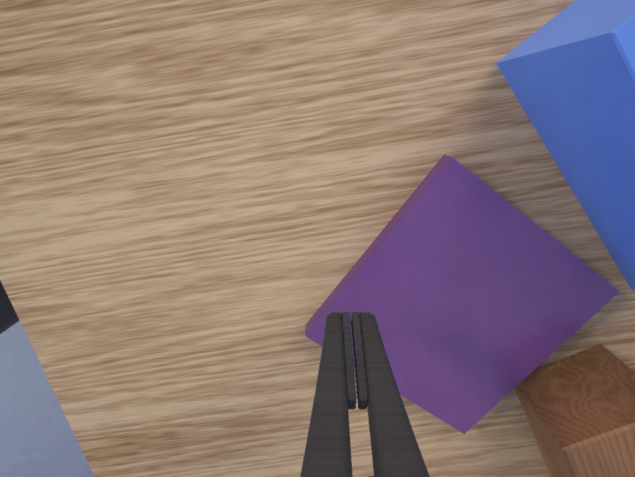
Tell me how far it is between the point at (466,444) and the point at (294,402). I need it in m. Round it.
approx. 0.1 m
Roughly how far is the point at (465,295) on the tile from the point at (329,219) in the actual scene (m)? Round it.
approx. 0.07 m
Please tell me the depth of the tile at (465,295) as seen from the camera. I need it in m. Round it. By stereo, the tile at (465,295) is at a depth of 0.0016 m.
That 0.0016 m doesn't fit this picture. I'd estimate 0.16 m.
